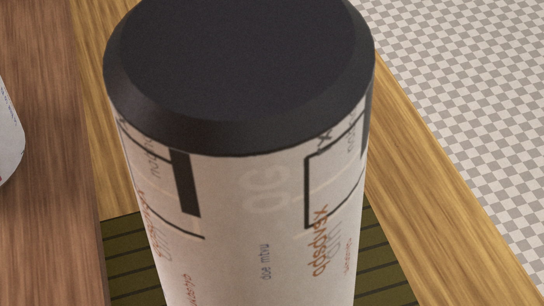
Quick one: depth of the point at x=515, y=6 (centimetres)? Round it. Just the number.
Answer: 148
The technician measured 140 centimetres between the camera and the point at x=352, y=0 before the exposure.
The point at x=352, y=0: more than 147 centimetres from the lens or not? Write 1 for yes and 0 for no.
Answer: 0
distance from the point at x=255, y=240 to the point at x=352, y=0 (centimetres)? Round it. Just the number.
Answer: 130
